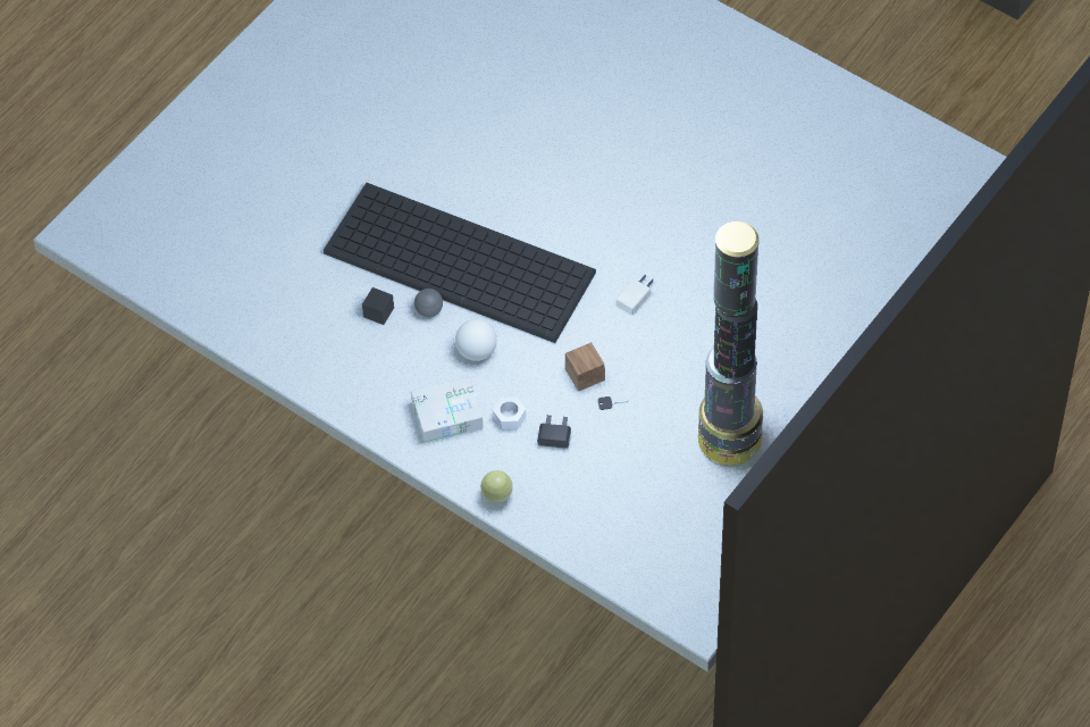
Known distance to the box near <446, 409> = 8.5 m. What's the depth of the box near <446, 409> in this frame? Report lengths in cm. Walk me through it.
Depth = 850.0 cm (given)
So the depth is 850.0 cm.
